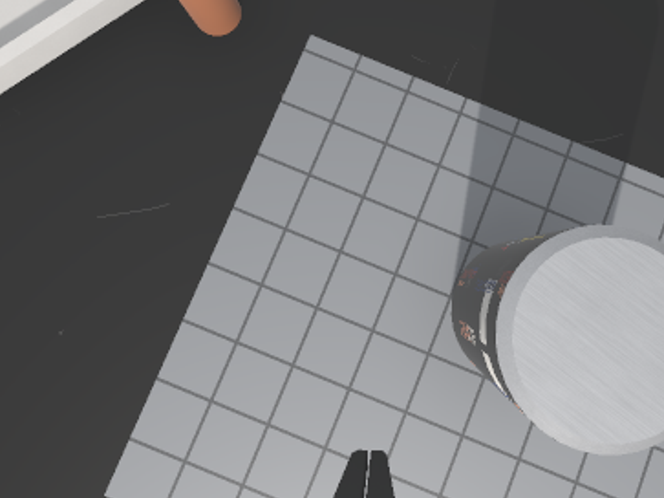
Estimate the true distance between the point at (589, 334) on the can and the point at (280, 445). approx. 17.1cm
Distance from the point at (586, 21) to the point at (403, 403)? approx. 20.6cm
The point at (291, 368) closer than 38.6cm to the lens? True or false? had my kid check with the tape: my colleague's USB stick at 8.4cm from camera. true
